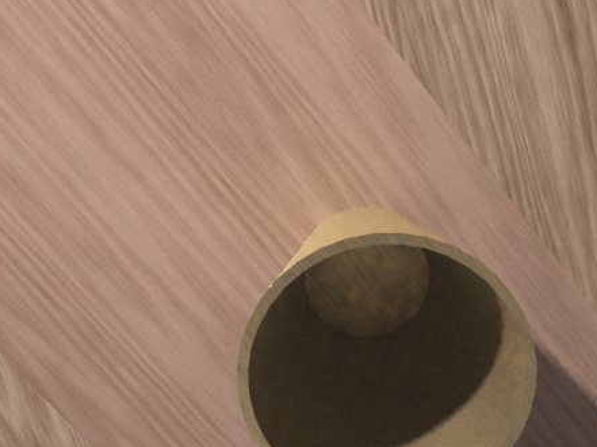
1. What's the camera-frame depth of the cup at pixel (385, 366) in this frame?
27.2 centimeters
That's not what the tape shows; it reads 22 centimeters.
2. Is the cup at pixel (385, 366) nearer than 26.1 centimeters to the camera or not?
yes
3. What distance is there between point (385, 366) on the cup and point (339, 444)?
4.4 centimeters
